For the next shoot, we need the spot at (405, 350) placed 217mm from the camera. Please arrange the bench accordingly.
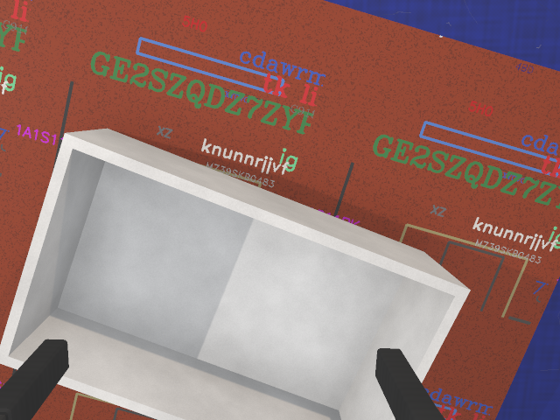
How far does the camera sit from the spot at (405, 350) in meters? around 0.287m
